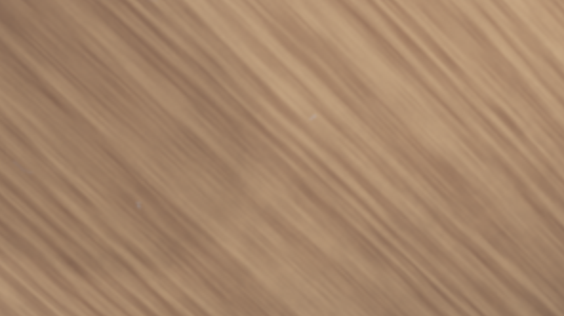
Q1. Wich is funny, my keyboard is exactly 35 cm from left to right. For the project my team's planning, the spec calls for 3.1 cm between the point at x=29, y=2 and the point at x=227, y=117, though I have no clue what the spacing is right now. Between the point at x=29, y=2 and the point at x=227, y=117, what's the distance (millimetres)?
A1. 57mm

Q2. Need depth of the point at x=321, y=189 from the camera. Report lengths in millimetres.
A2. 172mm

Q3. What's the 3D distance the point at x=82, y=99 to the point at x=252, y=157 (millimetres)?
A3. 46mm

